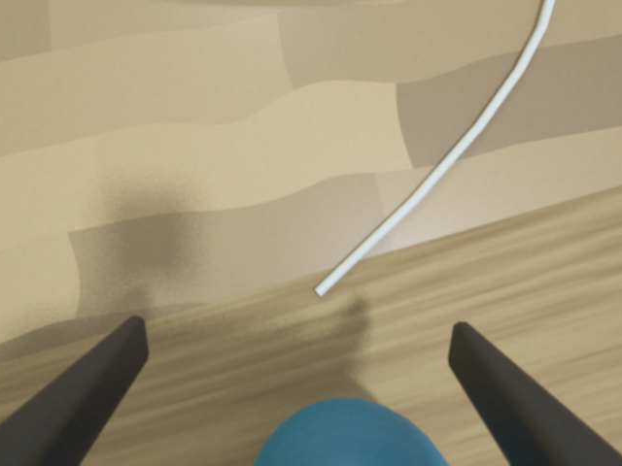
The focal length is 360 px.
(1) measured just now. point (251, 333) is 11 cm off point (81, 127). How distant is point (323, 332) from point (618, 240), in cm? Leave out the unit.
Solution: 12.1
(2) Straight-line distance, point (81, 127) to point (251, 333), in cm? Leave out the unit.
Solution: 11
